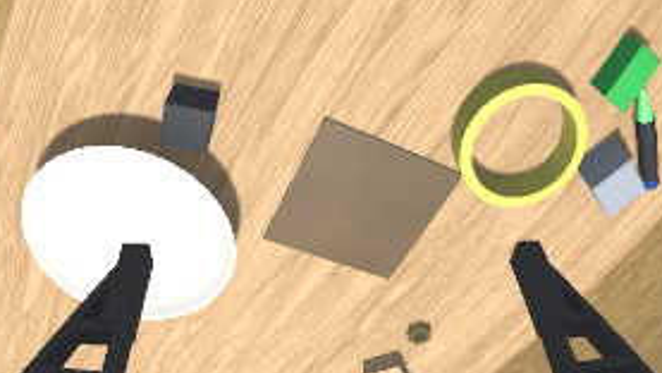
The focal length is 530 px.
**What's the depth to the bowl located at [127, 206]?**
36 centimeters

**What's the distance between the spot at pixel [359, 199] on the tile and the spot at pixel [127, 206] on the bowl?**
16.6 centimeters

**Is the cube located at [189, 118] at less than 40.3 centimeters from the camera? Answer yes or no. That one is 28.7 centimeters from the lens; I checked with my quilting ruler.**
Yes

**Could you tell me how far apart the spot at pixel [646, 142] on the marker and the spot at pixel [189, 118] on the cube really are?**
30.6 centimeters

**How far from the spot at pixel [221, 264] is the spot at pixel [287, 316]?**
9.5 centimeters

